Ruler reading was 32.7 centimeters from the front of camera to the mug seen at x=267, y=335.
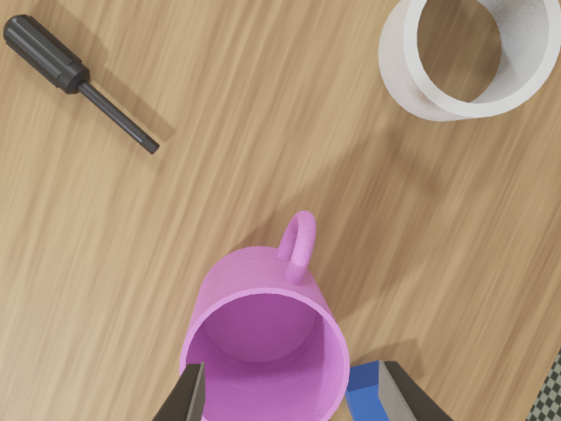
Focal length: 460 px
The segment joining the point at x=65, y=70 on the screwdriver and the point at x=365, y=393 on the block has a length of 28.4 centimeters.
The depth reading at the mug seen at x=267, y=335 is 32.7 centimeters.
